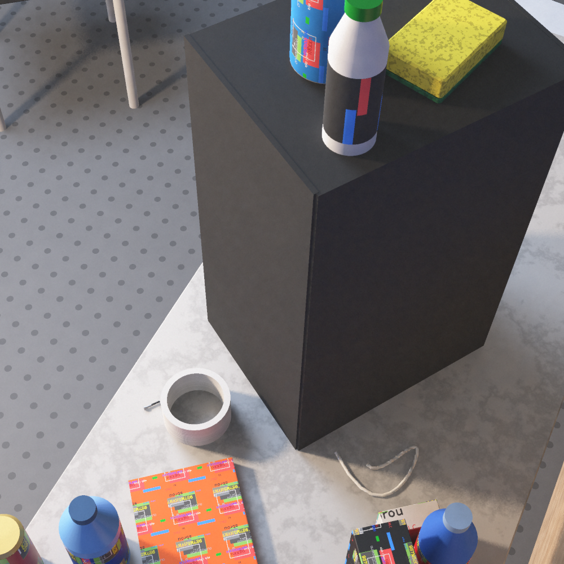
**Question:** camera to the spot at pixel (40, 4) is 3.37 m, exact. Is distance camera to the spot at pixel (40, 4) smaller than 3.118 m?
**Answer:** no

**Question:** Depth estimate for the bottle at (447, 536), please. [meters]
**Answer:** 1.165 m

